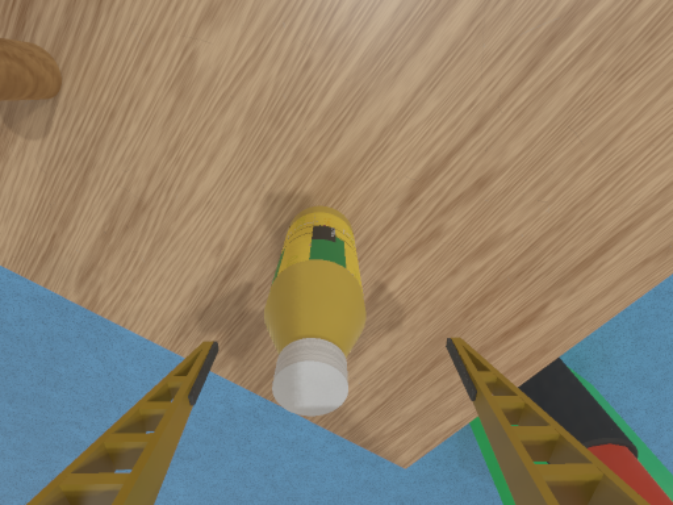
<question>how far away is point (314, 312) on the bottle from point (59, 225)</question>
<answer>~9 in</answer>
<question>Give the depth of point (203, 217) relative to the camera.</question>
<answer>Roughly 10 in.</answer>
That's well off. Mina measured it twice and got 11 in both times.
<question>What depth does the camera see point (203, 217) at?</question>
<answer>11 in.</answer>
